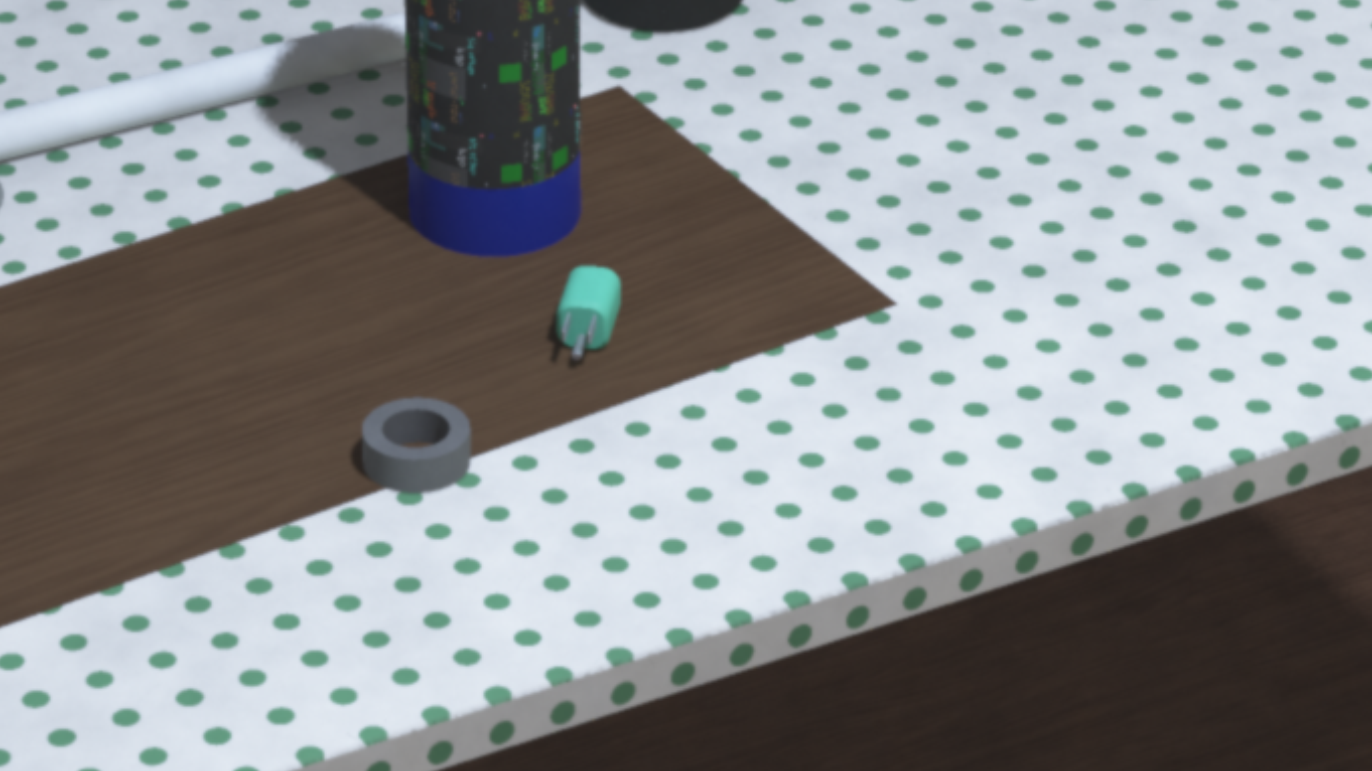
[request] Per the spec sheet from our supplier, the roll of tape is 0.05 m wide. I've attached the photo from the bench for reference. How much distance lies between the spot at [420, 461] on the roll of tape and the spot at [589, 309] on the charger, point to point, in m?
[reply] 0.14 m.
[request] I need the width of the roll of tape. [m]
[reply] 0.05 m.
